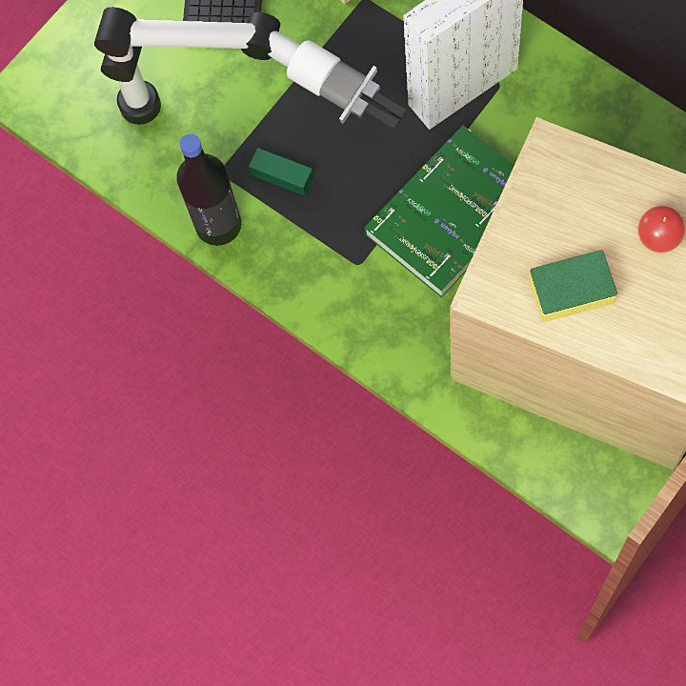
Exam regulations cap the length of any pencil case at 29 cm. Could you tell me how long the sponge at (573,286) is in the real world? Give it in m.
0.11 meters

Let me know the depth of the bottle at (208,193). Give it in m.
2.43 meters

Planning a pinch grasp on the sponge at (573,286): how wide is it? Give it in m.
0.07 meters

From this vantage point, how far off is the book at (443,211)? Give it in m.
2.59 meters

